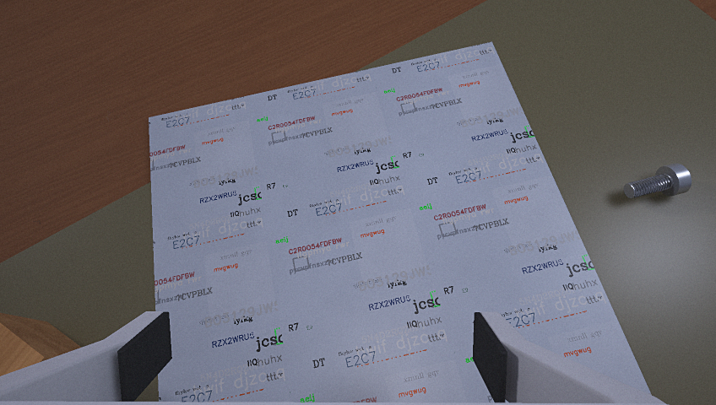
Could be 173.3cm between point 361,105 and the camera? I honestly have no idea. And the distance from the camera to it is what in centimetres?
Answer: 25.1
